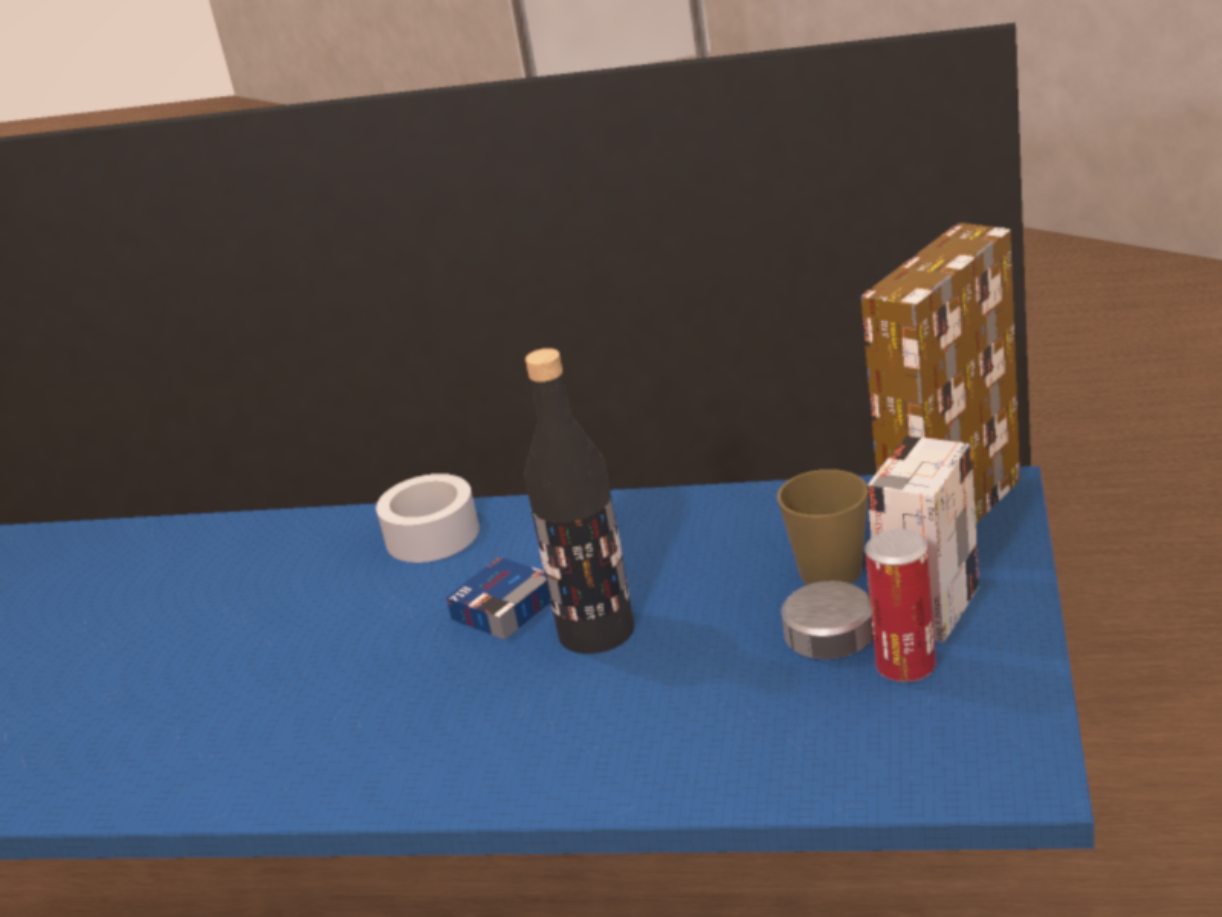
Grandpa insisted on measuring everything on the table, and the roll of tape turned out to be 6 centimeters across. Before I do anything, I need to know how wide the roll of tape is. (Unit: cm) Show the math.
Real size = 6.0 cm (your figure)
Answer: 6.0 cm
